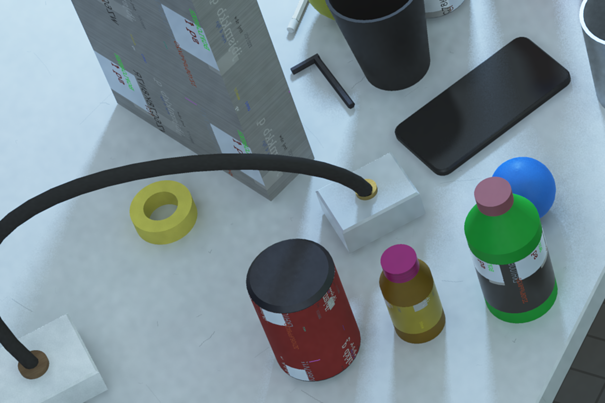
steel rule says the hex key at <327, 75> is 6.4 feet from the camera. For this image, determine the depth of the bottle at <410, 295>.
5.7 feet
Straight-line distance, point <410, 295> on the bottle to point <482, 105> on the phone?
0.7 feet
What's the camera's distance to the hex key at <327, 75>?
6.4 feet
